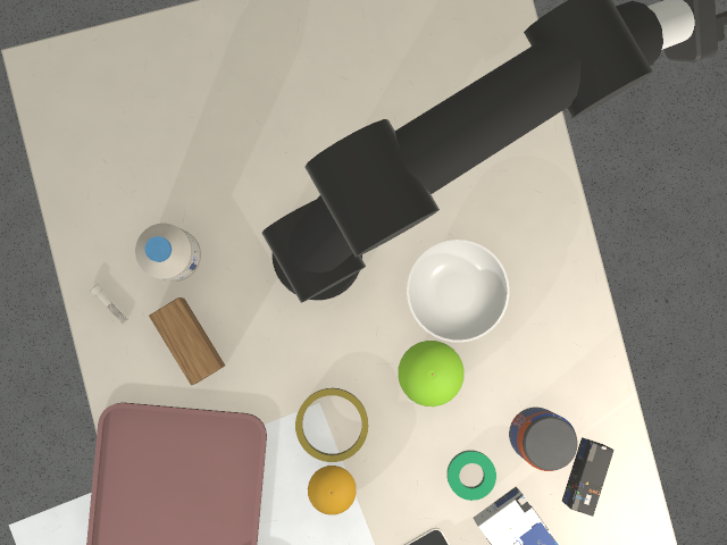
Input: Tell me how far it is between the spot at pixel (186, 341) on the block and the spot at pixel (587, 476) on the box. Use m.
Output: about 0.5 m
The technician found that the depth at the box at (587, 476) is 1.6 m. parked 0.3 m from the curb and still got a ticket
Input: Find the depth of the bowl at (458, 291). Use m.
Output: about 1.7 m
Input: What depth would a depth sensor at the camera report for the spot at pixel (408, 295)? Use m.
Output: about 1.6 m
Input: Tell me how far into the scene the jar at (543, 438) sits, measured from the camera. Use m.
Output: about 1.5 m
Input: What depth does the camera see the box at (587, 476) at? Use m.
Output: 1.6 m
